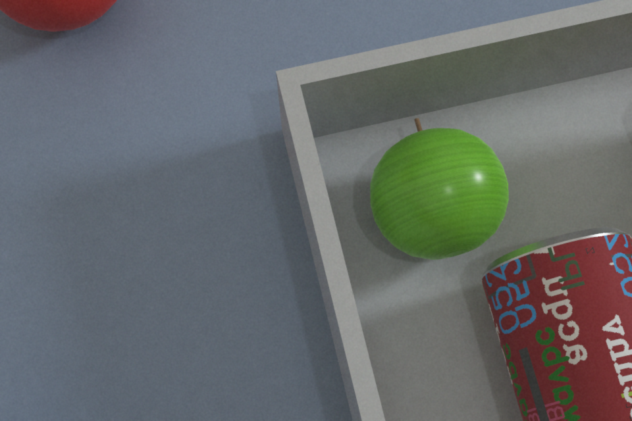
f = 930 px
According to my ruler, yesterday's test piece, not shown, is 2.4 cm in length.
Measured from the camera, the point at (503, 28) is 45.4 cm away.
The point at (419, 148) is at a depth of 44.4 cm.
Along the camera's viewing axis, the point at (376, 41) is 53.5 cm out.
